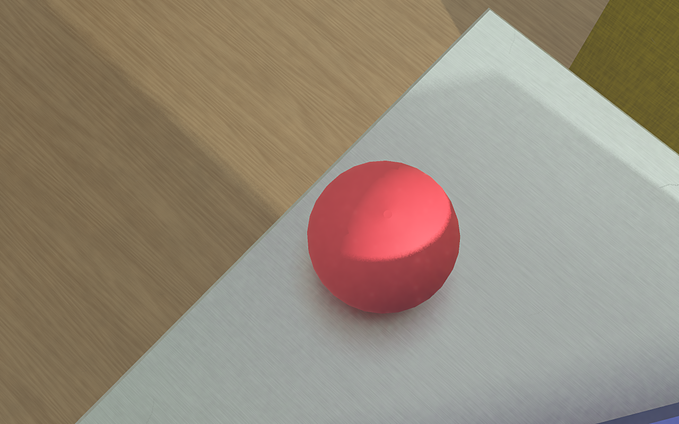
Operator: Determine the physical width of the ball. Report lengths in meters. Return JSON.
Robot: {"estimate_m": 0.066}
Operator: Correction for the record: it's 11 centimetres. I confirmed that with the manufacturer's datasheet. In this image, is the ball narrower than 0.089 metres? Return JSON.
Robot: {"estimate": false}
